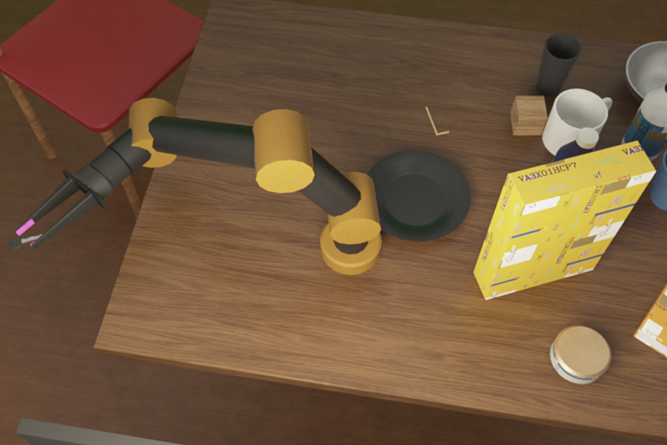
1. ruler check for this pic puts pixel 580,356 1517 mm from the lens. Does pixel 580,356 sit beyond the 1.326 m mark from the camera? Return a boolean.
true
